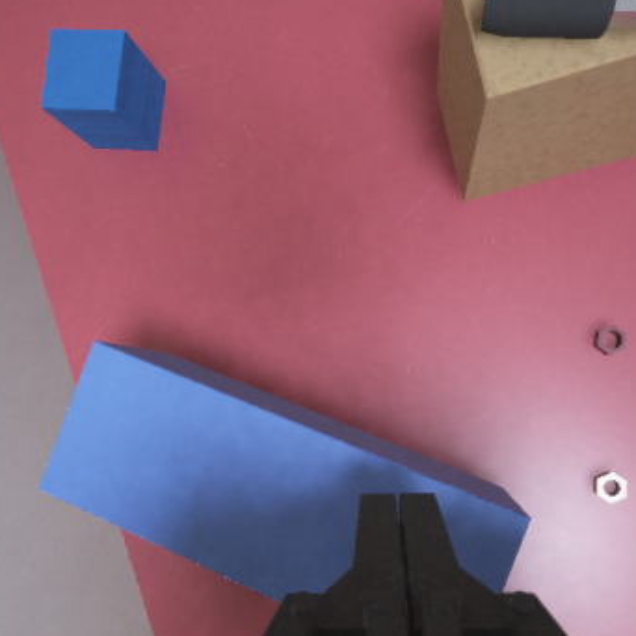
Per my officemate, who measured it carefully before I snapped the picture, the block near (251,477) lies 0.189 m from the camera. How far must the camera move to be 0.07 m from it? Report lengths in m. That comes to 0.119 m.
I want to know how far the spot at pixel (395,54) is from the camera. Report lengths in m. Depth: 0.275 m.
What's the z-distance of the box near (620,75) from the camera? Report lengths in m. 0.171 m from the camera.
